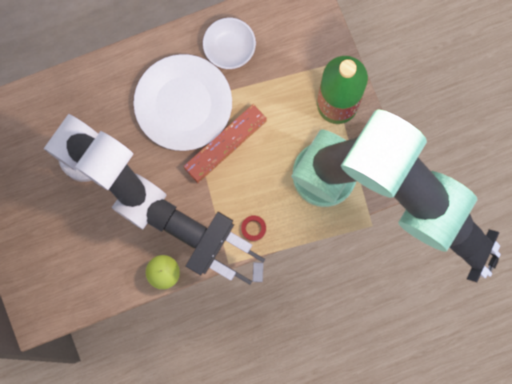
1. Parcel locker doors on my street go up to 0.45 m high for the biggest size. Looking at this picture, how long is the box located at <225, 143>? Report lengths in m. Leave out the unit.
0.19
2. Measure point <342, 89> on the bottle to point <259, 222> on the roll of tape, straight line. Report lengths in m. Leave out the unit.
0.36
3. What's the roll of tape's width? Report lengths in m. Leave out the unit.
0.05
